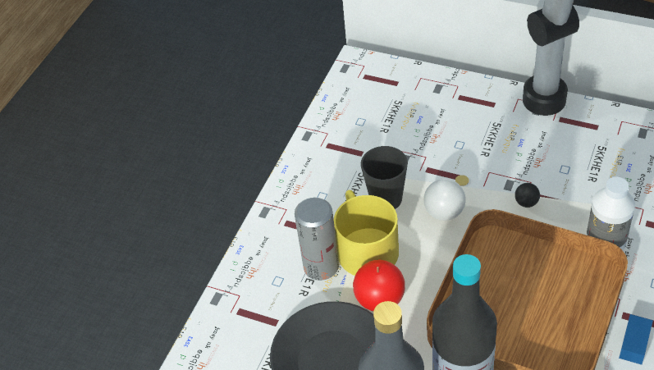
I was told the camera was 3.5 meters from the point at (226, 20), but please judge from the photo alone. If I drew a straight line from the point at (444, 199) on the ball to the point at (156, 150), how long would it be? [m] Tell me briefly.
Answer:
Around 1.28 meters.
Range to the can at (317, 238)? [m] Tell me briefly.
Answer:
About 1.4 meters.
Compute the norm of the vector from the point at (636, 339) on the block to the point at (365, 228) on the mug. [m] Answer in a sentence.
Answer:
I get 0.42 meters.
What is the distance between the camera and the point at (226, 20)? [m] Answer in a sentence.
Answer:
I'd estimate 2.92 meters.
